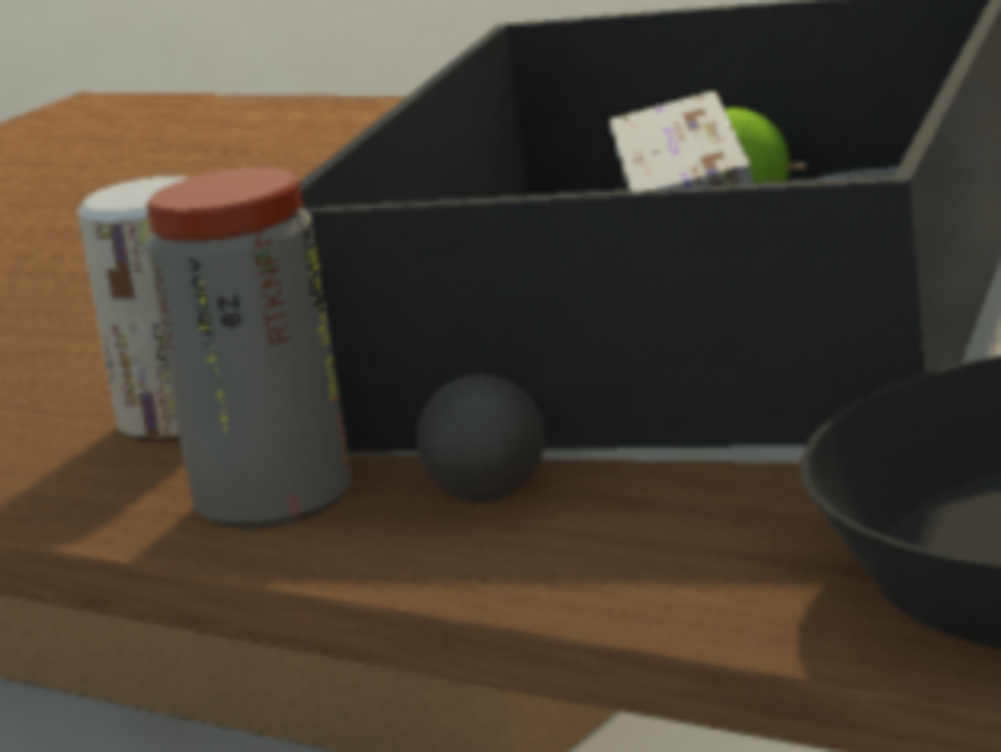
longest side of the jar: 15.9 centimetres.
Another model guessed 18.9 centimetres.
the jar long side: 15.9 centimetres.
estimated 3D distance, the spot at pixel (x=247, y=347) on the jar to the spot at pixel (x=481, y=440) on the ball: 11 centimetres.
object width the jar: 7.1 centimetres.
